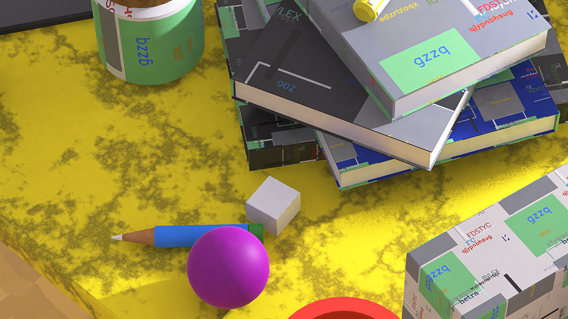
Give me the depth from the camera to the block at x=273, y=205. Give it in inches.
That's 48.4 in.

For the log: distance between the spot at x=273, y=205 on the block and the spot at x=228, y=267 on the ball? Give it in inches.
It's about 3.3 in.

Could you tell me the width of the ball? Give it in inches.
Just about 2.2 in.

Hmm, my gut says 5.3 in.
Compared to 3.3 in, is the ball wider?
no

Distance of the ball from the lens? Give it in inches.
Close to 45.7 in.

